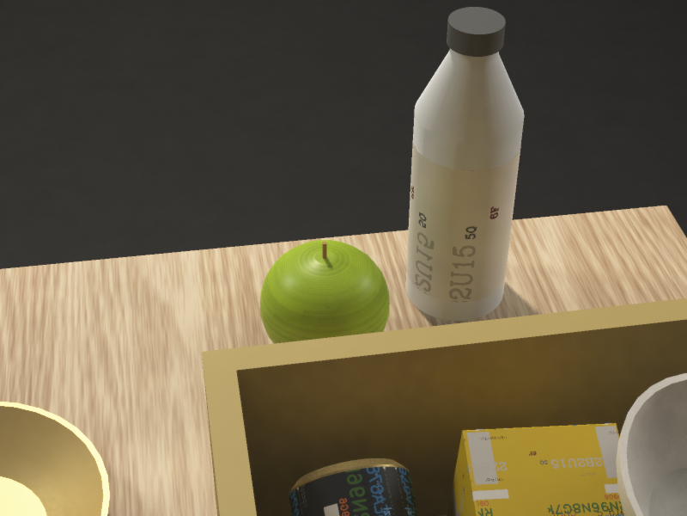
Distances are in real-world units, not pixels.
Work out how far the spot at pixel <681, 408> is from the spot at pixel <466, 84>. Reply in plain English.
About 21.6 cm apart.
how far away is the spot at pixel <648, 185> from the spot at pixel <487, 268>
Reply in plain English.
It's about 125.3 cm.
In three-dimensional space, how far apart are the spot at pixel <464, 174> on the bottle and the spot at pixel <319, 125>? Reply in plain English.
Straight line: 137.4 cm.
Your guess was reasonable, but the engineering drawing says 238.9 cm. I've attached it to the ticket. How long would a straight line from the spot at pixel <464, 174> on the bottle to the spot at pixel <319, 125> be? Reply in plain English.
The stated value is 238.9 cm.
